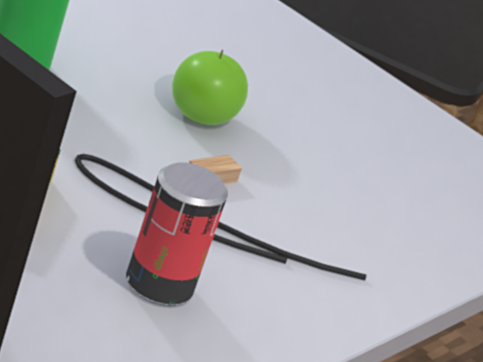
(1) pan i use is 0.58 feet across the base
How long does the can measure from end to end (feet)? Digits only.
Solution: 0.4
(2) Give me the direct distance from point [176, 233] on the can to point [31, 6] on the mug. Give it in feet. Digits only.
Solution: 1.2
